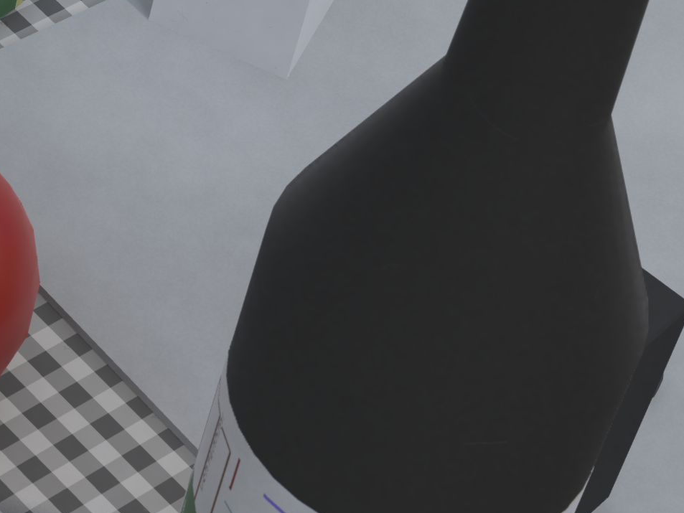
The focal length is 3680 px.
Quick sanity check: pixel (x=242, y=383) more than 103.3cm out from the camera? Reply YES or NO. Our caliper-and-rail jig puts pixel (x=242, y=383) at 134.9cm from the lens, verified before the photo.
YES.

